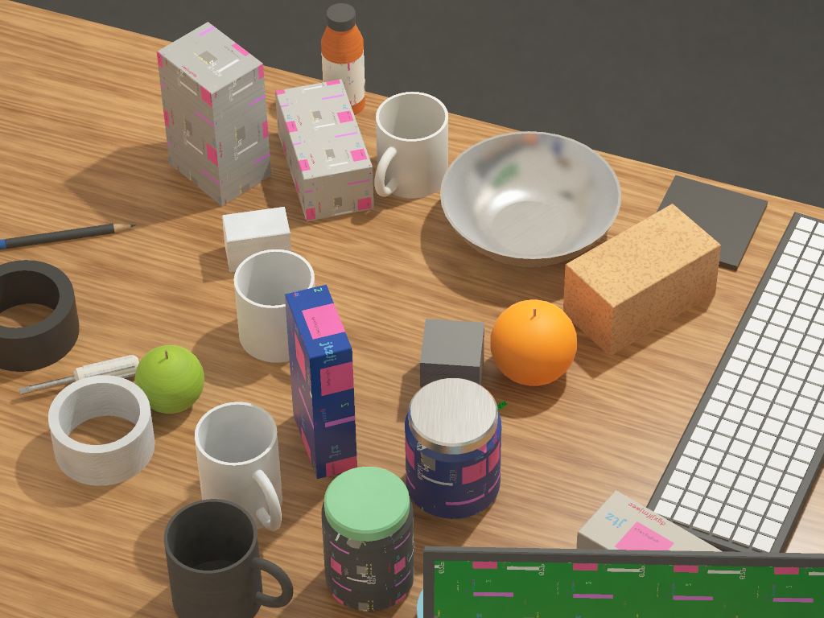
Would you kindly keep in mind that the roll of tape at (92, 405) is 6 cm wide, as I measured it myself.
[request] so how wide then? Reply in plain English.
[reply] 6 cm wide.
